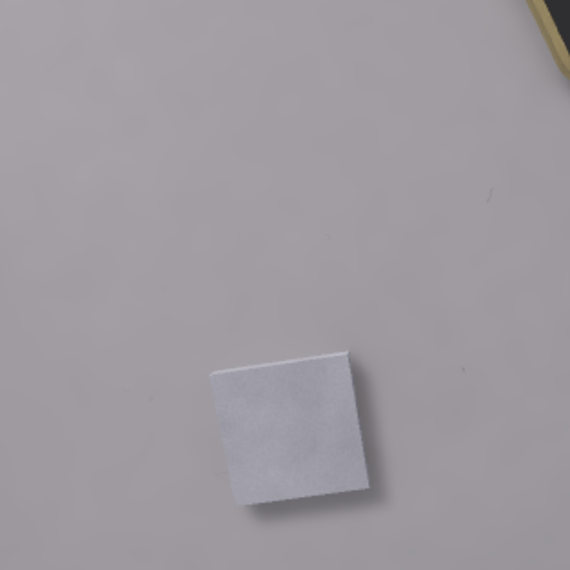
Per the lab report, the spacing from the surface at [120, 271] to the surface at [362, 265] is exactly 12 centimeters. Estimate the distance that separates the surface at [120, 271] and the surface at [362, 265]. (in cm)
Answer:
12 centimeters
